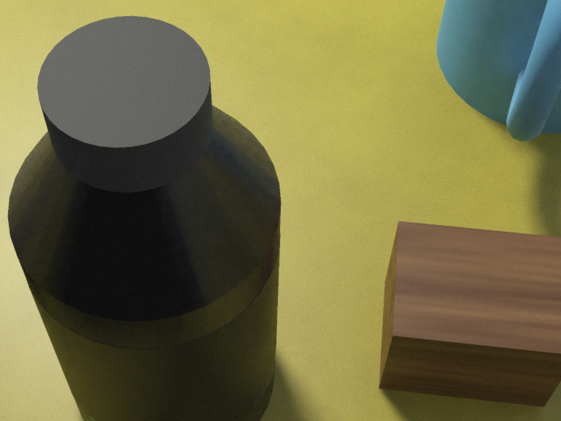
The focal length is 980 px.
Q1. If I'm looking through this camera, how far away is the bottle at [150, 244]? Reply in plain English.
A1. 7 in or so.

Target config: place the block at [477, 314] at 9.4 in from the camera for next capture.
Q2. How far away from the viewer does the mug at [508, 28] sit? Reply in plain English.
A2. Somewhere near 11.4 in.

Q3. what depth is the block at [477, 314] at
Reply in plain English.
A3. The depth is 9.7 in.

